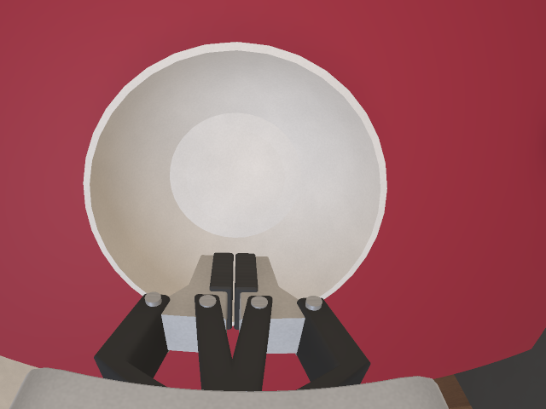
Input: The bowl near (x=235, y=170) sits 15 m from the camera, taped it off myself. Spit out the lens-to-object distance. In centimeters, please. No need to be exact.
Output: I think there's been a mix-up: it looks like 15 centimeters, not 15 m.
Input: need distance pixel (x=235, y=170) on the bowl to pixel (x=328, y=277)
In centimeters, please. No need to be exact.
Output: 7 centimeters
